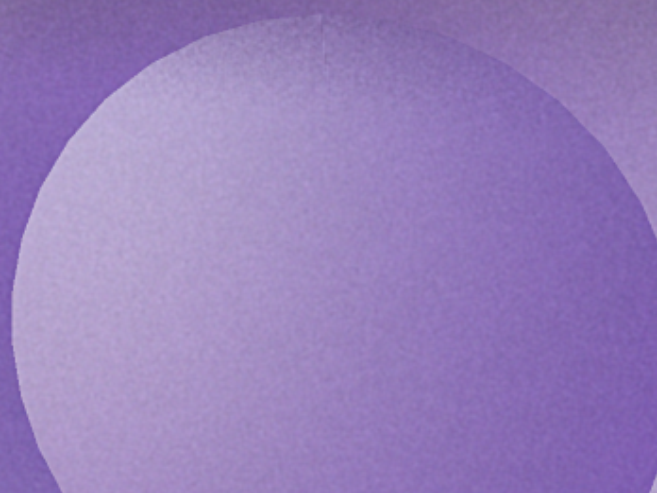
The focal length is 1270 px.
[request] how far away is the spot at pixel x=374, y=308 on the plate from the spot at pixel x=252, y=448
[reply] That's roughly 4.3 cm.
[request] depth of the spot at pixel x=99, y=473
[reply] It's 29 cm away.
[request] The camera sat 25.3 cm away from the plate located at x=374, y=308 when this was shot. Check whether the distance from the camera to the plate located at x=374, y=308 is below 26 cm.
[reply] Yep
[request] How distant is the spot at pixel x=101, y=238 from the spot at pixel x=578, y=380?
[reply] 10 cm
